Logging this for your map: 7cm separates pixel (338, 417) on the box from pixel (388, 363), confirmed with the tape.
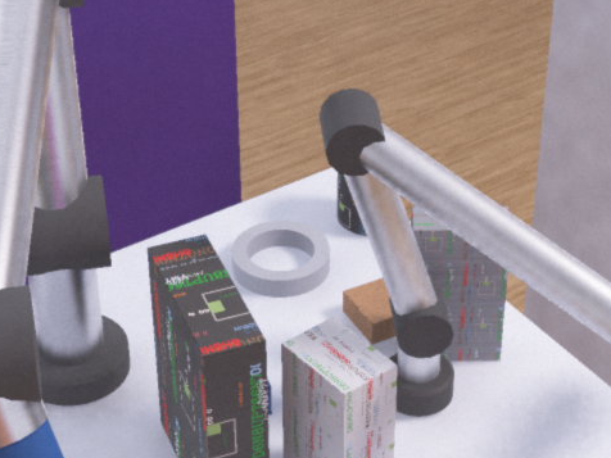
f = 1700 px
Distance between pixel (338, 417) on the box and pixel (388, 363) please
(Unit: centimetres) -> 7cm
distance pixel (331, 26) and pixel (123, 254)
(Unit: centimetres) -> Approximately 226cm
